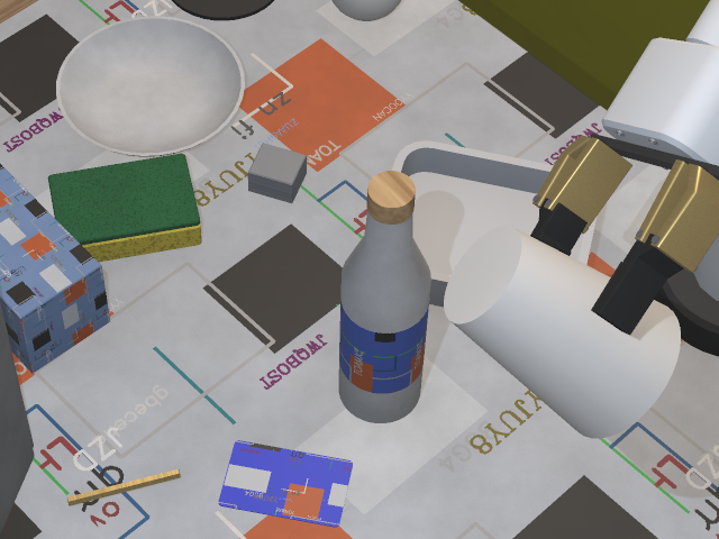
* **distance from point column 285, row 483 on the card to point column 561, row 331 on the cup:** 38.3 centimeters
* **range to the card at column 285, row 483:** 127.2 centimeters
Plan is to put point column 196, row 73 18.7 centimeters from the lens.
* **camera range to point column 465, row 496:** 127 centimeters
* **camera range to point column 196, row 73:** 149.2 centimeters
